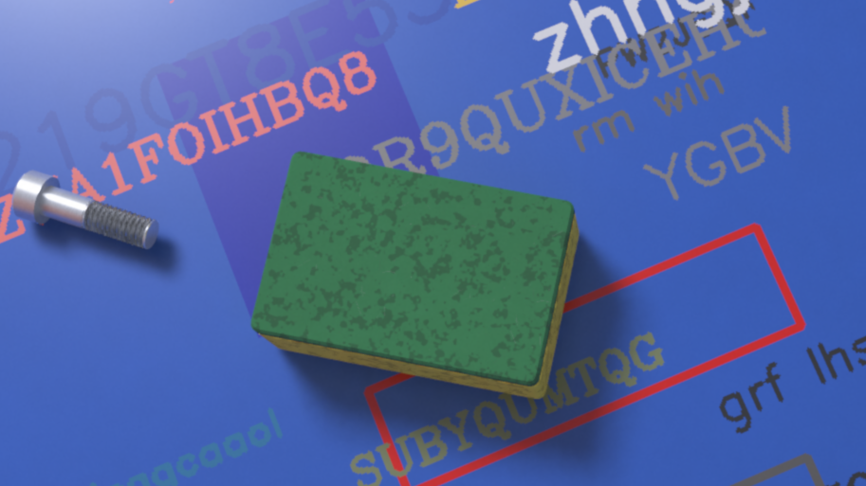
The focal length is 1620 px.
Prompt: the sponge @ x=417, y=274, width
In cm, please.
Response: 7 cm.

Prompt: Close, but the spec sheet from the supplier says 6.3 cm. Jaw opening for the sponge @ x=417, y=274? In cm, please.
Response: 6.3 cm.

